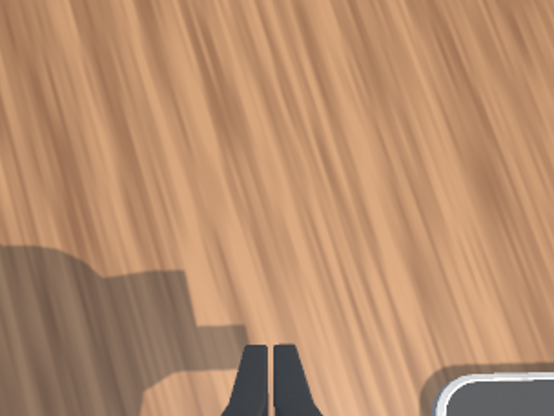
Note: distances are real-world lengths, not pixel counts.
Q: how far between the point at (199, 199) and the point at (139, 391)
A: 53 mm
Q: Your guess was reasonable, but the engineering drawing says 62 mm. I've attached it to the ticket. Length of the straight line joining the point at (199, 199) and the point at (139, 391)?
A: 62 mm
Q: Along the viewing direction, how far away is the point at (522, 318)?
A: 242 mm
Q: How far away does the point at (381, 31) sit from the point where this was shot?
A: 269 mm
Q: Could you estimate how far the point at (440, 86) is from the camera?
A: 264 mm
